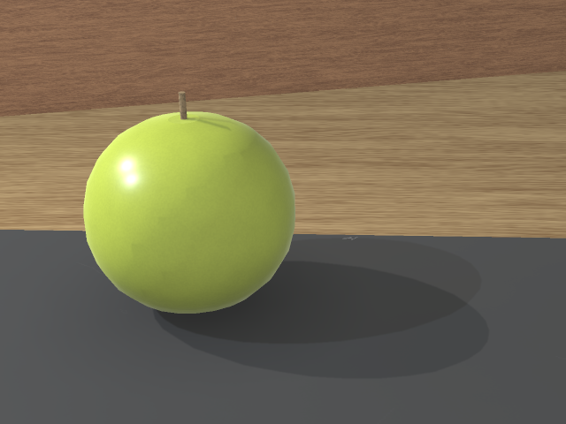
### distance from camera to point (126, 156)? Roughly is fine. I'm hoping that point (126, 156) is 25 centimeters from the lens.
Roughly 30 centimeters from the viewpoint.

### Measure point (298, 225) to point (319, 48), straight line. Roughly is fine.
Estimated: 145 centimeters.

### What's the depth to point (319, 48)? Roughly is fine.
Depth: 359 centimeters.

